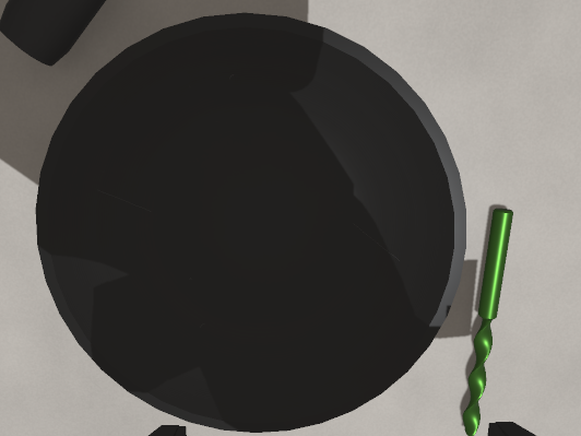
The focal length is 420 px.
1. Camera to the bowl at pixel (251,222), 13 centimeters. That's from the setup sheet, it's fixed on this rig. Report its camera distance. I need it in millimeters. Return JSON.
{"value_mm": 130}
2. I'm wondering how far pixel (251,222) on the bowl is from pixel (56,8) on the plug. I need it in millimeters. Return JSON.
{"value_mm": 77}
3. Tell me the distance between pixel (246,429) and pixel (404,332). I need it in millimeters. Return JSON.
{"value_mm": 54}
